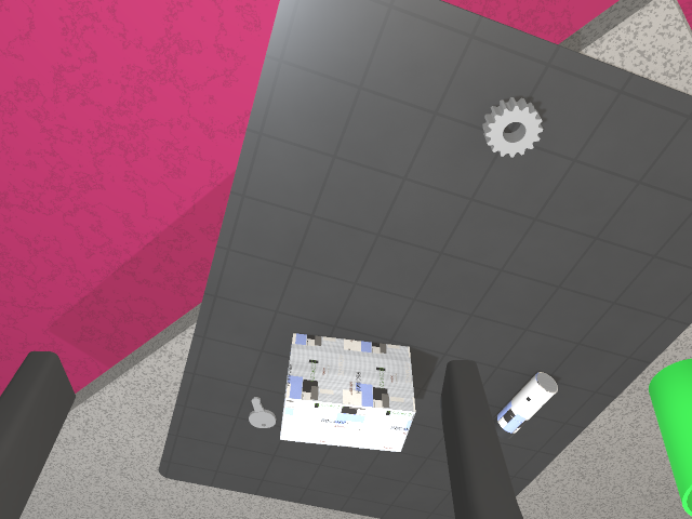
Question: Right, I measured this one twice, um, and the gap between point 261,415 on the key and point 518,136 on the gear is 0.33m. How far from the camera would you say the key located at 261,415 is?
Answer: ~0.525m

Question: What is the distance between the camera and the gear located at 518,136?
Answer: ~0.345m

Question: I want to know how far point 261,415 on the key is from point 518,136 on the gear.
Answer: 0.33m

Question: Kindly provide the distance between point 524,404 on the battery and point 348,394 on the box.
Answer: ~0.161m

